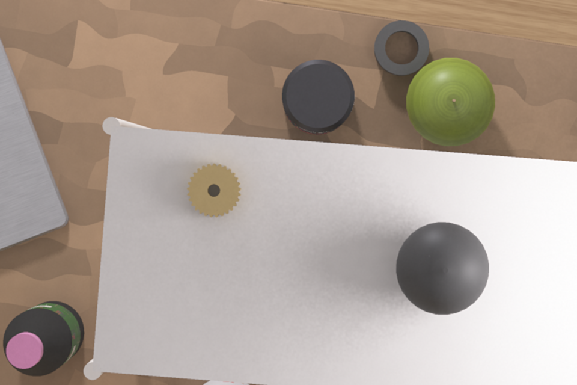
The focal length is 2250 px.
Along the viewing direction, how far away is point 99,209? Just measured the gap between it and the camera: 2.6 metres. 2.6 metres
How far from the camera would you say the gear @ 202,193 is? about 2 metres
